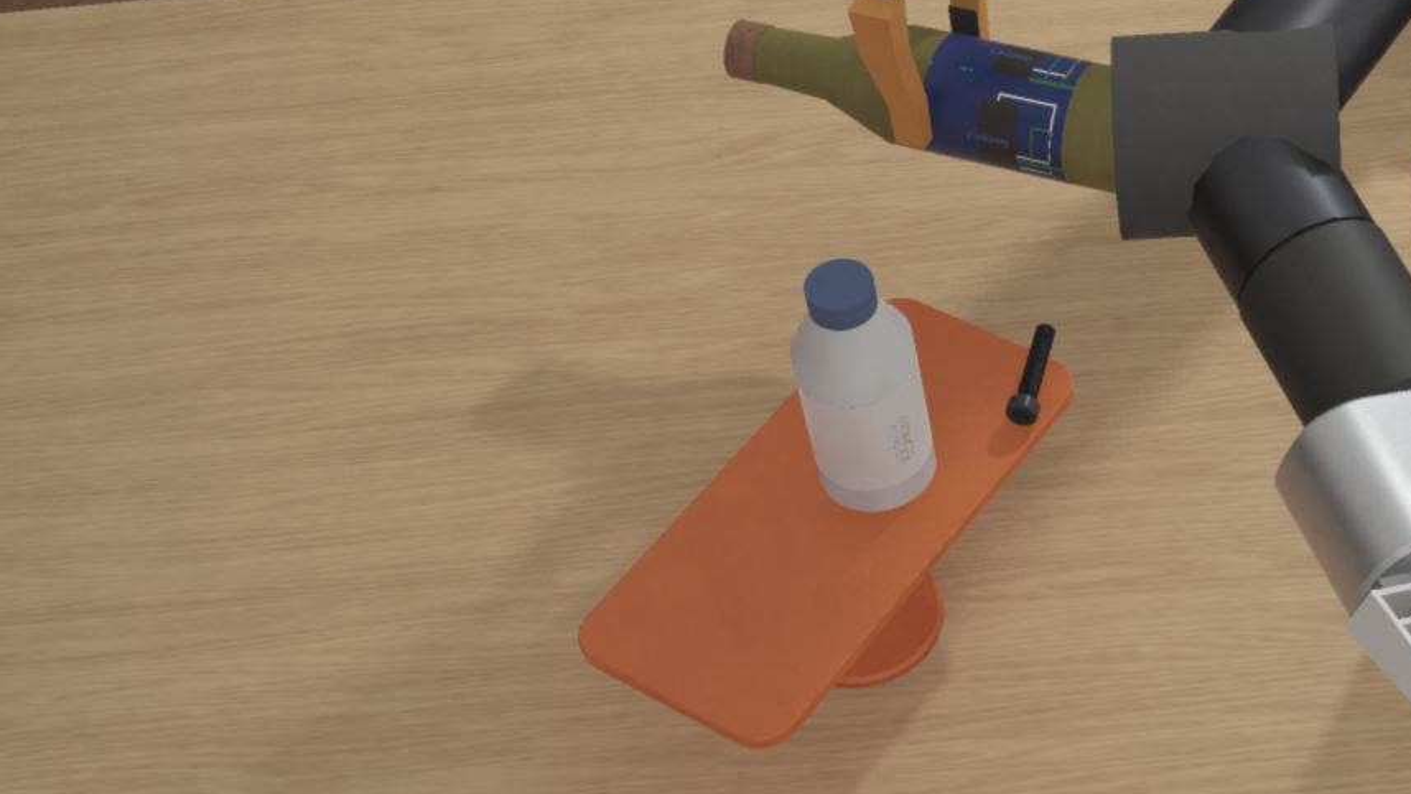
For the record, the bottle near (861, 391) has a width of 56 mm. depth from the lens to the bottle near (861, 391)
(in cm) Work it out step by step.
True span ≈ 5.6 cm (your figure)
Opposite edges: (800, 396), (919, 372)
Span in pixels = √((919 − 800)² + (396 − 372)²) = 121 px
Focal length ≈ 2560 px
Distance from the camera = focal length × true span ÷ span in pixels = 2560 × 5.6 ÷ 121 = 118.5 cm
